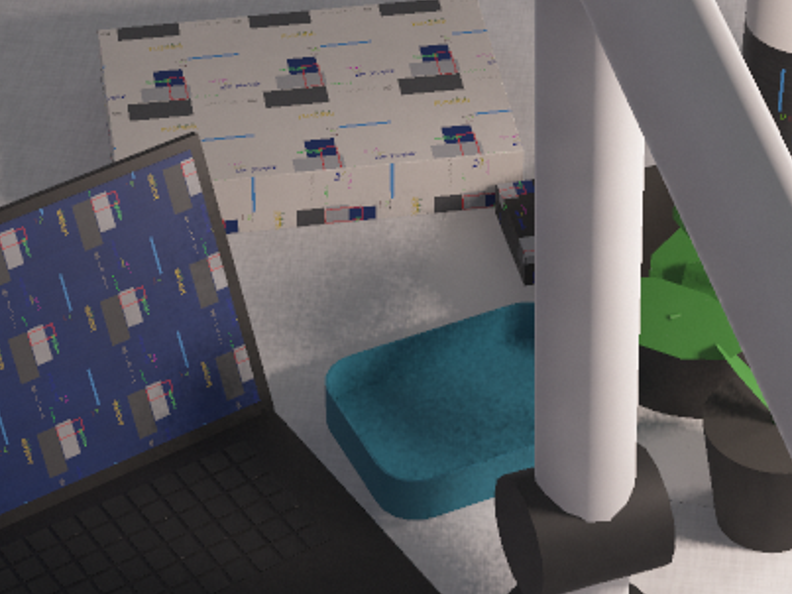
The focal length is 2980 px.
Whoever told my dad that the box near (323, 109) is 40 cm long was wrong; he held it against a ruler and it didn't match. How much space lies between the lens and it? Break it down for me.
Physical span ≈ 30.1 cm
Opposite edges: (108, 137), (506, 99)
Span in pixels = √((506 - 108)² + (137 - 99)²) = 400 px
Depth = focal length · physical span / span in pixels = 2980 · 30.1 / 400 = 224.2 cm
